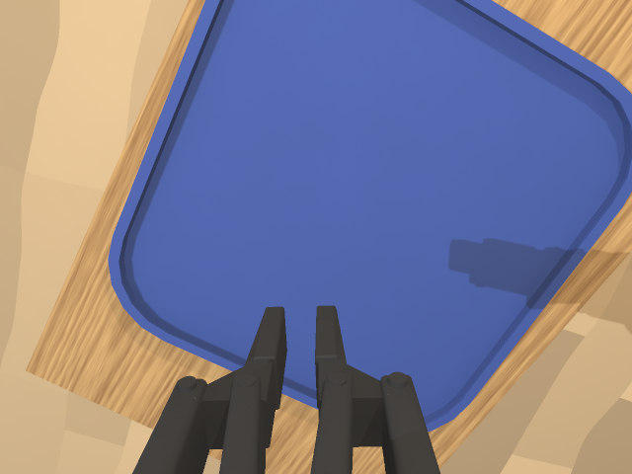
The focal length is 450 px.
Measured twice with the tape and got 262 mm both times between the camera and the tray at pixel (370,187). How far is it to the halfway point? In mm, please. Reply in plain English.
That comes to 131 mm.
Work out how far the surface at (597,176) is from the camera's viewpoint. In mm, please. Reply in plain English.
257 mm.
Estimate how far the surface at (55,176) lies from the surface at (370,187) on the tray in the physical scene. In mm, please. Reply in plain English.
It comes to 187 mm.
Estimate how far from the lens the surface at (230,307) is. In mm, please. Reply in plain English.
289 mm from the camera.
